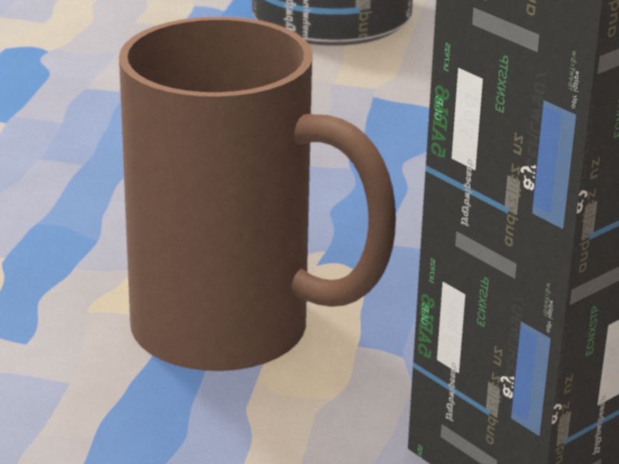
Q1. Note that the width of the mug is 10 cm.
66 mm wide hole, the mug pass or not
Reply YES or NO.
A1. NO.

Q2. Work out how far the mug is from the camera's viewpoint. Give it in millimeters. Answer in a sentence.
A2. The mug has a depth from the camera of 604 mm.

